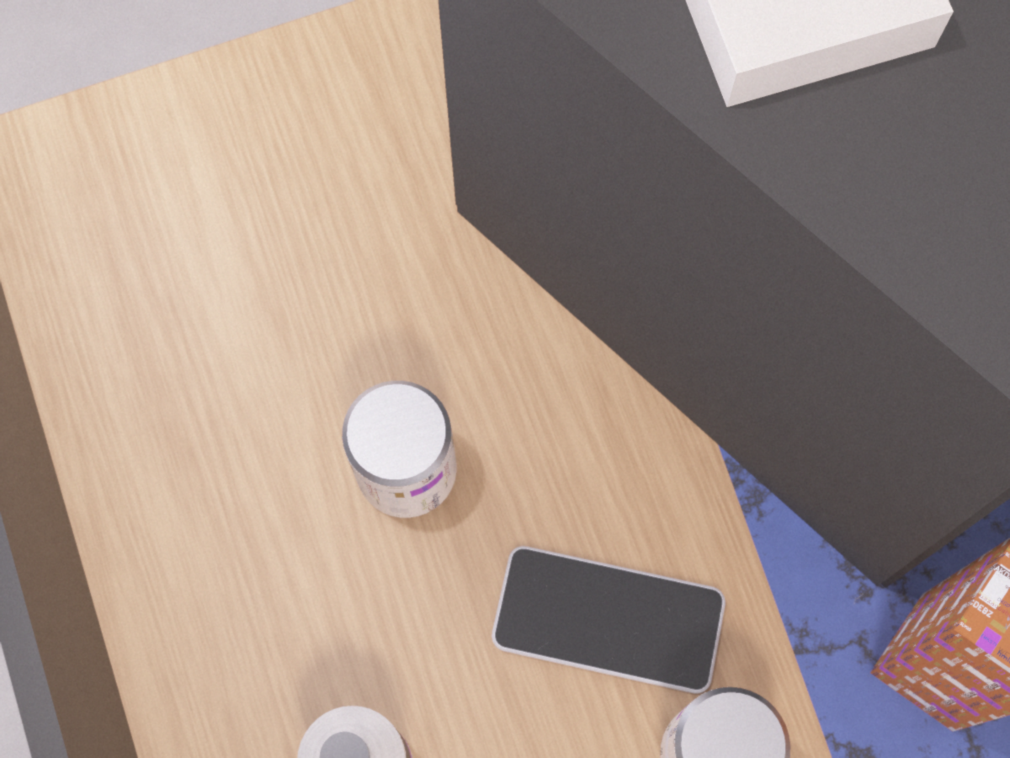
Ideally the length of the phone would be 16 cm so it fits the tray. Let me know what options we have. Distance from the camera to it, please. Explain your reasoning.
Real size ≈ 15.7 cm
Edges: (501, 595), (717, 643)
Size in the image = sqrt((717 - 501)^2 + (643 - 595)^2) = 221 px
Focal length ≈ 1610 px
Depth = focal length * real size / size in the image = 1610 * 15.7 / 221 = 114.4 cm
